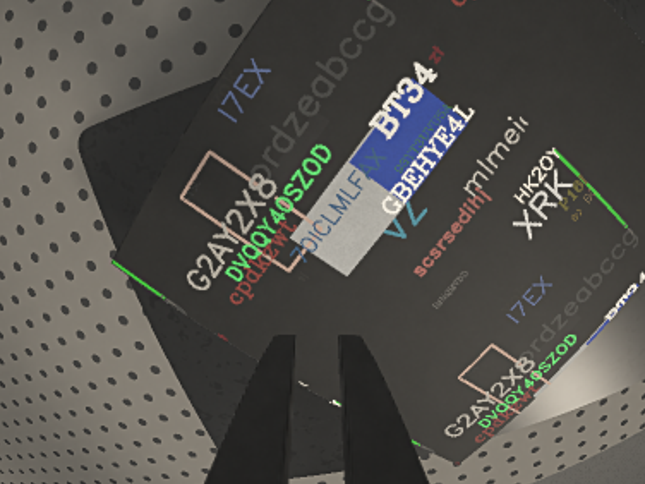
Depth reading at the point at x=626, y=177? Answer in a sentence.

Its depth is about 131 mm.

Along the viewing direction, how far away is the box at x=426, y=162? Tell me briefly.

Approximately 132 mm.

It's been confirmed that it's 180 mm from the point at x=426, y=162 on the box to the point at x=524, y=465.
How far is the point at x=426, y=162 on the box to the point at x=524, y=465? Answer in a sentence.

It's 180 mm, as stated.

